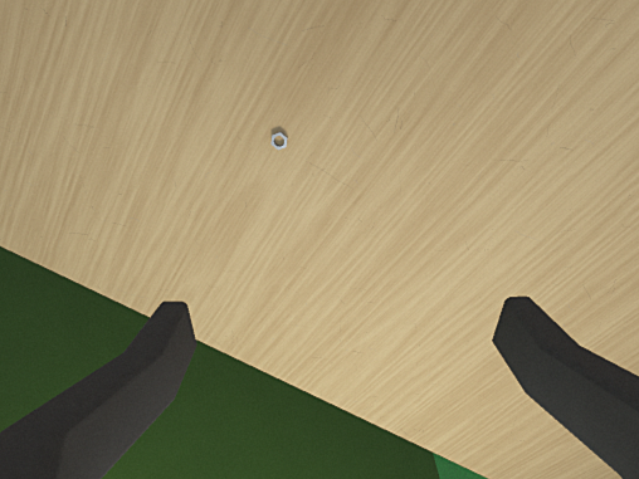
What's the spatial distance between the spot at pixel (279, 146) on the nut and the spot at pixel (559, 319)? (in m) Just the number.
0.356
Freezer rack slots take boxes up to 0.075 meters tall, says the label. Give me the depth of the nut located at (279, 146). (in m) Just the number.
0.288
